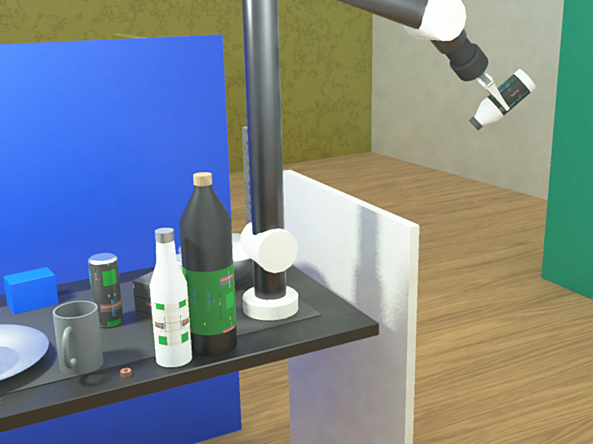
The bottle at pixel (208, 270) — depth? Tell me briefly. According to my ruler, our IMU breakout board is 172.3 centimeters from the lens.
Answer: Maybe 122.2 centimeters.
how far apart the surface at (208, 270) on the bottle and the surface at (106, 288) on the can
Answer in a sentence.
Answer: I'd say 25 centimeters.
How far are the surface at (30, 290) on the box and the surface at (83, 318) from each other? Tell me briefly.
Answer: About 32.4 centimeters.
